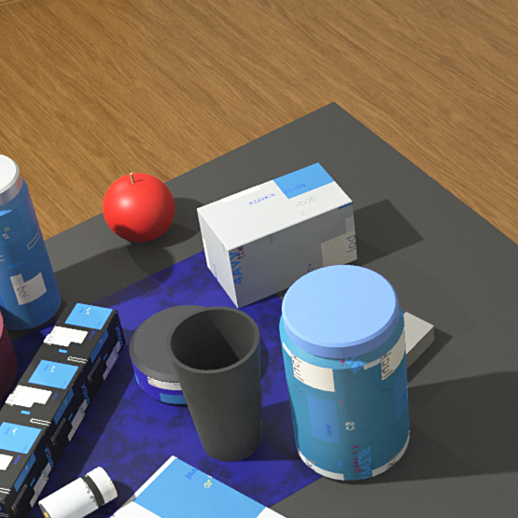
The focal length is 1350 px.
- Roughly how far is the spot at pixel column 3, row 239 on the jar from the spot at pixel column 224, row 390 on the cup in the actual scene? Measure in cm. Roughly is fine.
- It comes to 24 cm.
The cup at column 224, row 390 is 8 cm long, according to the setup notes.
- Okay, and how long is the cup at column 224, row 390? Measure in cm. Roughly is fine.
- 8 cm end to end.
